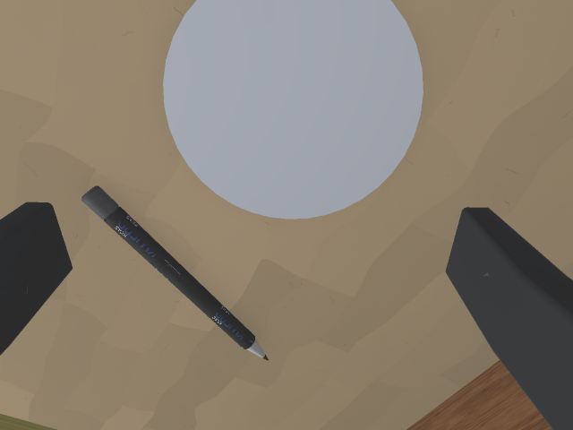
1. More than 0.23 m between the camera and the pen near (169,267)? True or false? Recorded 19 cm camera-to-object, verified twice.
false
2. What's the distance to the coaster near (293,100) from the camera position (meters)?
0.149 m
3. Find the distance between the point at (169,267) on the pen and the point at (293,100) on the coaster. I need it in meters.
0.102 m
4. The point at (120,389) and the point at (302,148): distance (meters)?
0.215 m
